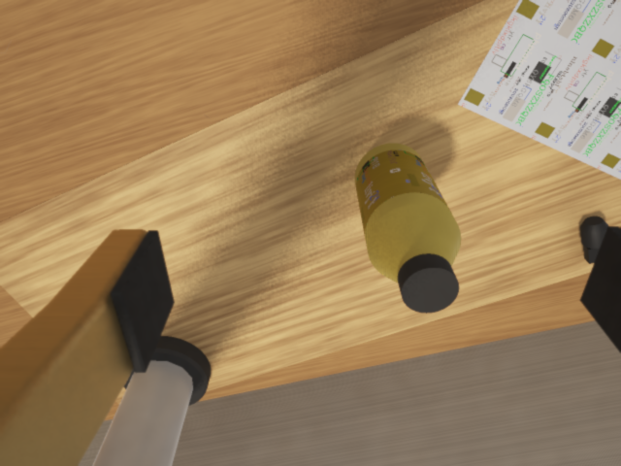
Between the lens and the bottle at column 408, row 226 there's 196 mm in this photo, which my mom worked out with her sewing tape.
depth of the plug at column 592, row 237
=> 286 mm
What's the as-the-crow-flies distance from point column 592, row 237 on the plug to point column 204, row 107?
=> 254 mm
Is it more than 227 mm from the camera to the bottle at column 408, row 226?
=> no
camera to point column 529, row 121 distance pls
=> 262 mm
